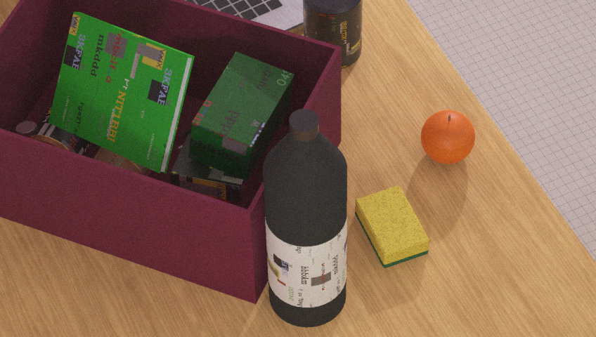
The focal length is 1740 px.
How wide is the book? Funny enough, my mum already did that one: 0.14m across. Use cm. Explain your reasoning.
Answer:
Actual span ≈ 14.0 cm (from the question)
No estimate is needed, so the answer is 14.0 cm.
